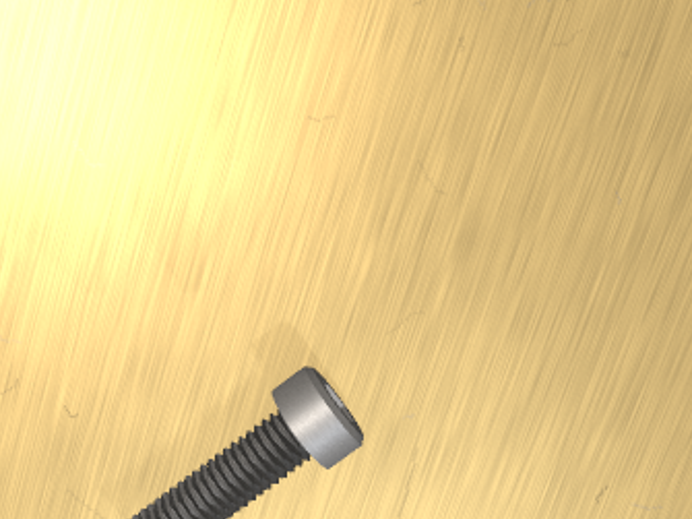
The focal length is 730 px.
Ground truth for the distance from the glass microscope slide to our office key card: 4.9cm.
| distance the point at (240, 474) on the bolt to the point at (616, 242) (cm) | 12 |
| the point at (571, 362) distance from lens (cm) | 21 |
